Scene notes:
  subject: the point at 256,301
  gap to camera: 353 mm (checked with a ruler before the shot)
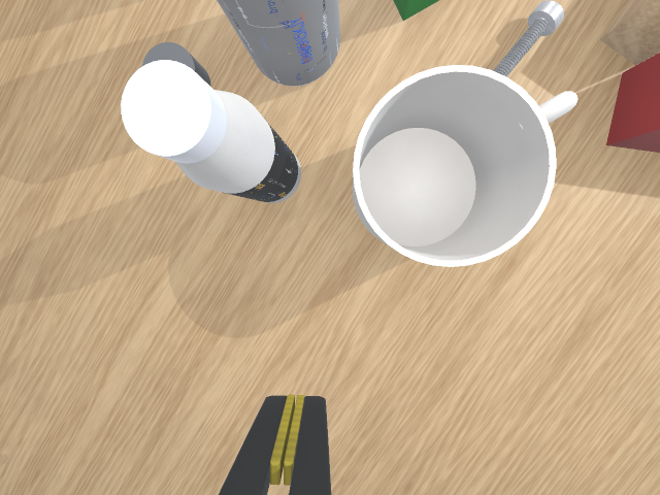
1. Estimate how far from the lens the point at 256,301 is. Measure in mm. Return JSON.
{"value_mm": 353}
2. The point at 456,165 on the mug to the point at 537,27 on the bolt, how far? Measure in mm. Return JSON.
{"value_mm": 137}
